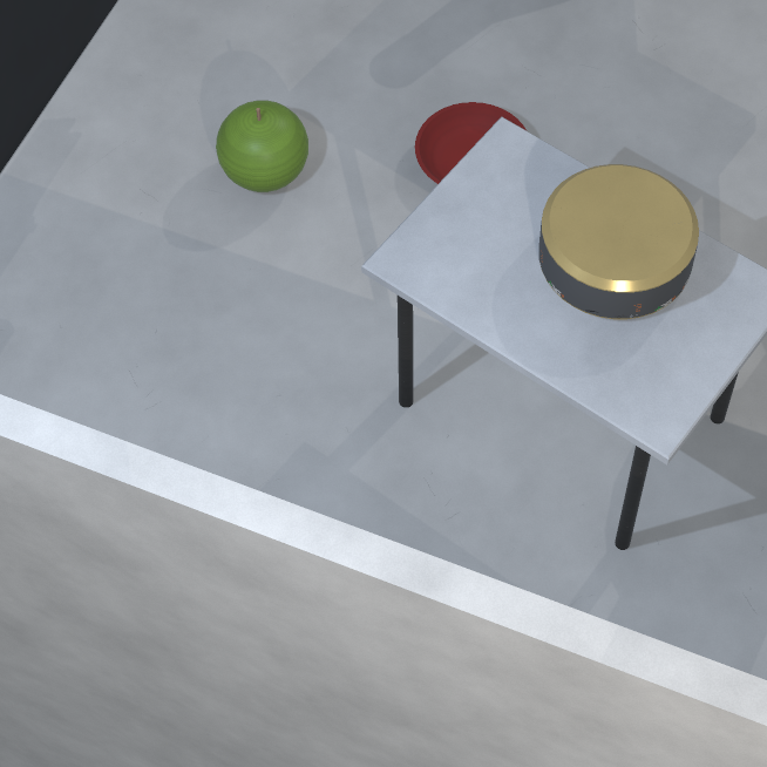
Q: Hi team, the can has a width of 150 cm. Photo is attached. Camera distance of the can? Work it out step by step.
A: 150 cm can't be right, so I'll go by the picture.
True size ≈ 8.2 cm
Edge pixels: (541, 230), (694, 252)
Size in pixels = sqrt((694 - 541)^2 + (252 - 230)^2) = 155 px
Focal length ≈ 1750 px
Depth = focal length * true size / size in pixels = 1750 * 8.2 / 155 = 92.6 cm
